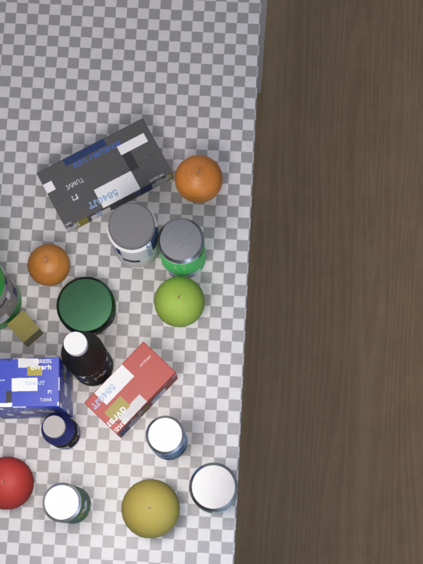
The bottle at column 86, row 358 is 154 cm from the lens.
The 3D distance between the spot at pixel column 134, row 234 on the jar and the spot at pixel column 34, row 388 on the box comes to 22 cm.
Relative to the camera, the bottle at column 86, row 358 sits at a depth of 154 cm.
